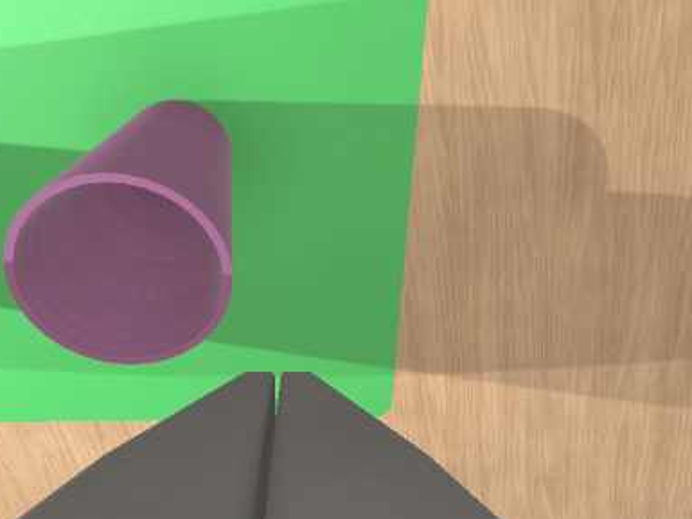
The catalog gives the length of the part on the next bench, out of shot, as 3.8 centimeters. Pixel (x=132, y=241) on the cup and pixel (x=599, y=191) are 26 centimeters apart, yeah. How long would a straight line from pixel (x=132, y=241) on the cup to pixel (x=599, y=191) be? 26 centimeters
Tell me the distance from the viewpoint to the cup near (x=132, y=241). Around 30.2 centimeters
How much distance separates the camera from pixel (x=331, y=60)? Around 31.5 centimeters
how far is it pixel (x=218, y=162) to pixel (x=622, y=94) Around 21.9 centimeters
